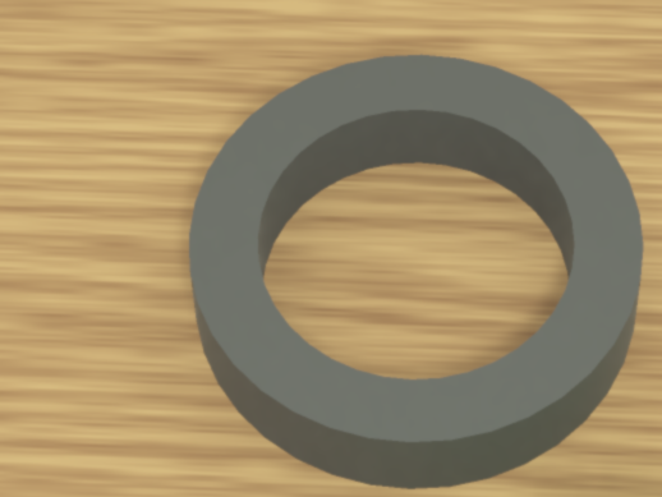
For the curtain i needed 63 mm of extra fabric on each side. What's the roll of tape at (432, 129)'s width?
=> 107 mm.
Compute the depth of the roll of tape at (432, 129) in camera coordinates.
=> 731 mm.
